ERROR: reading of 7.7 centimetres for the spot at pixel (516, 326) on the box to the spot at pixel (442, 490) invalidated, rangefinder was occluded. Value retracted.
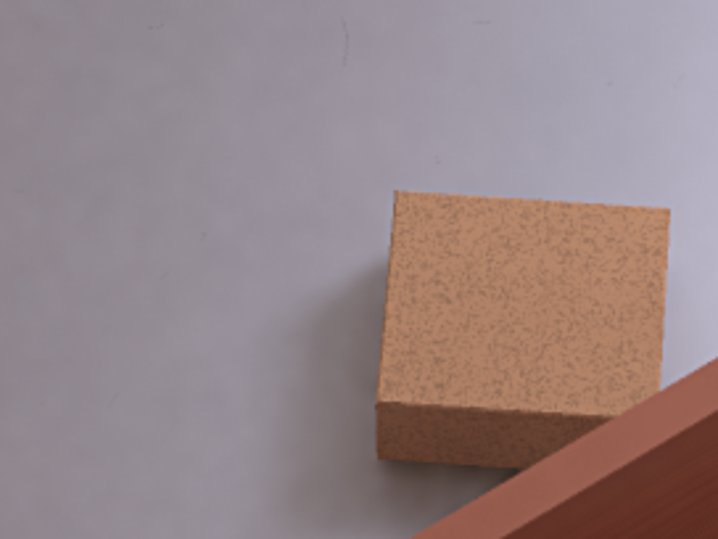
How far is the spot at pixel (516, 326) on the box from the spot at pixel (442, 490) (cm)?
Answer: The segment joining the spot at pixel (516, 326) on the box and the spot at pixel (442, 490) has a length of 5.3 centimetres.
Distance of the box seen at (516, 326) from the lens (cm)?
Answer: The range from the camera to the box seen at (516, 326) is 120.9 centimetres.
